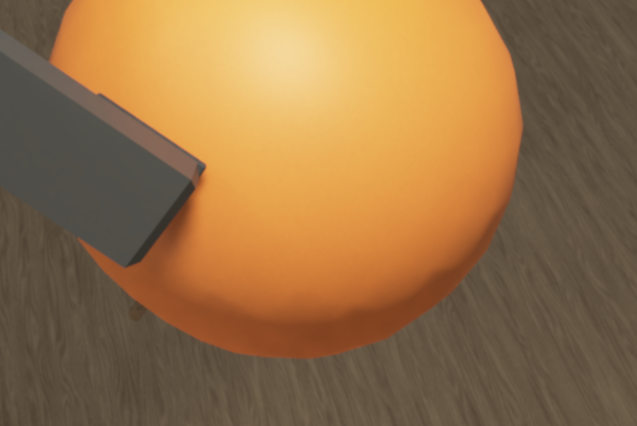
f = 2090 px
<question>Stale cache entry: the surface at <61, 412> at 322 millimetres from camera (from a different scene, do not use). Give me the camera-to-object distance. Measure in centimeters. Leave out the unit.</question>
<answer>247.8</answer>
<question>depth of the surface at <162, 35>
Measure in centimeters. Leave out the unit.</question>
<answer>32.2</answer>
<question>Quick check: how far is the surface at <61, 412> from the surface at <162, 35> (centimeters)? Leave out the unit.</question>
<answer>219</answer>
